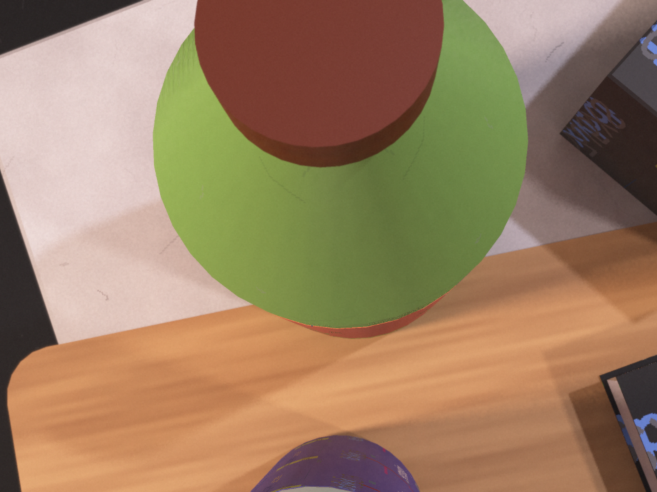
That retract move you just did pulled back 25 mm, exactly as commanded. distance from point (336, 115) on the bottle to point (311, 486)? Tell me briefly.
About 95 mm.
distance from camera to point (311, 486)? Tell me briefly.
192 mm.
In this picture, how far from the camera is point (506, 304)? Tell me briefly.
Roughly 323 mm from the viewpoint.
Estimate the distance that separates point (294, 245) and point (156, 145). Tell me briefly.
About 39 mm.
